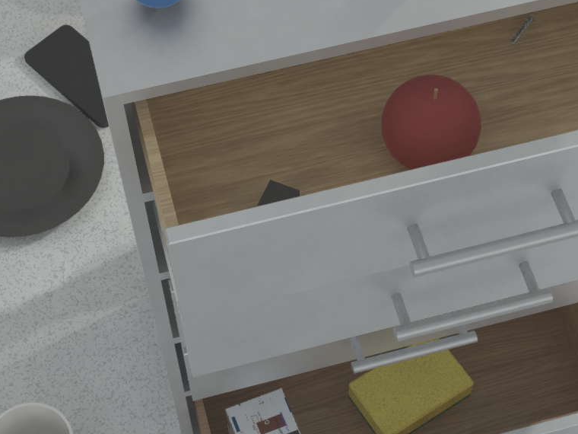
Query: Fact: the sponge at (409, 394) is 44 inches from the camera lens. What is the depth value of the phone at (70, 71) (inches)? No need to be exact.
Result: The camera is 52 inches from the phone at (70, 71).
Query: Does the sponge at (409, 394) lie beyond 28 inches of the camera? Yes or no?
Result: Yes
